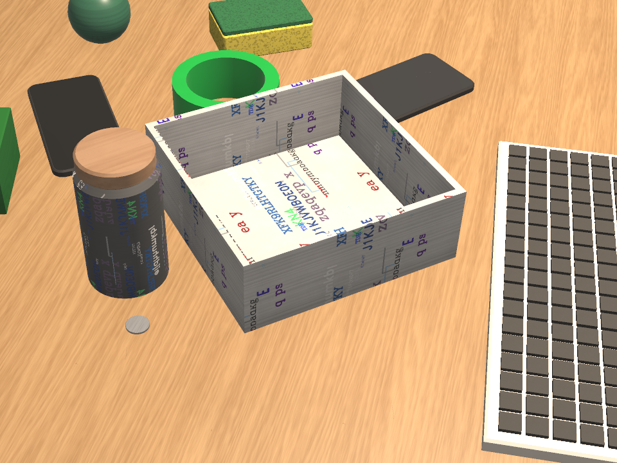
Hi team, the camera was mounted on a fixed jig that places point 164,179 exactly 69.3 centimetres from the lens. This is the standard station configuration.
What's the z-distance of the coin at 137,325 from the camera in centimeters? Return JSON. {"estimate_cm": 63.2}
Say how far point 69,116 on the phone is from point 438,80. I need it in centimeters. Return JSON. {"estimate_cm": 29.4}
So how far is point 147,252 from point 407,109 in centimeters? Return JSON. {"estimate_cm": 27.2}
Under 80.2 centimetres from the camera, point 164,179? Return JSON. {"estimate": true}
